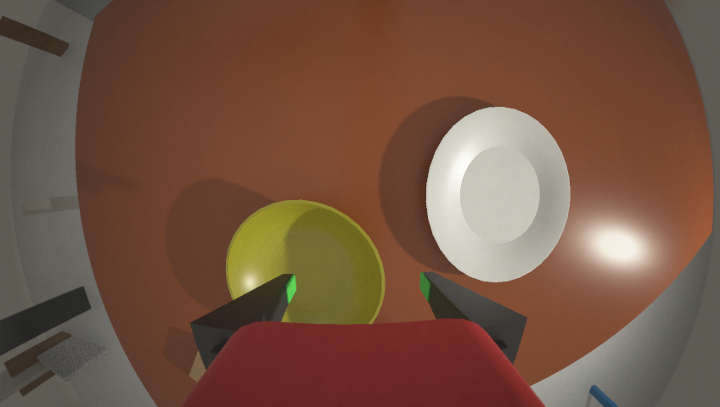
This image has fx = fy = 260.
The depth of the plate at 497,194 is 26.3 cm.
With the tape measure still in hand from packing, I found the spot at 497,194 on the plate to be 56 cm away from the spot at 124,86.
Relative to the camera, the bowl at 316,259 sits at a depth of 26.7 cm.
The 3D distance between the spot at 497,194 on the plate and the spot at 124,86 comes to 56 cm.
